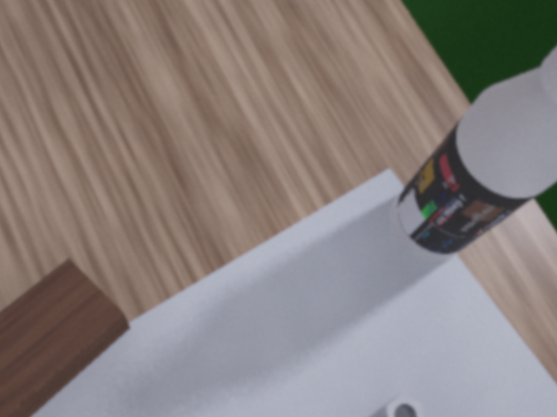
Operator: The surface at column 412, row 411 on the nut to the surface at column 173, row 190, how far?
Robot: 18.1 cm
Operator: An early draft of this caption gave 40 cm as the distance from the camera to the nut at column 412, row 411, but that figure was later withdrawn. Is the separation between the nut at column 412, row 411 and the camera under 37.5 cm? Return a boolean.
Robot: True
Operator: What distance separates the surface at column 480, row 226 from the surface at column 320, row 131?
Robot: 12.5 cm
